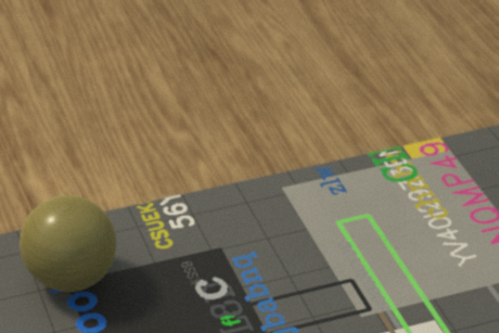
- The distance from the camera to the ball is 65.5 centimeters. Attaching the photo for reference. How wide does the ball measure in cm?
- Approximately 4.7 centimeters
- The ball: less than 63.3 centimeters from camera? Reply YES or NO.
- NO
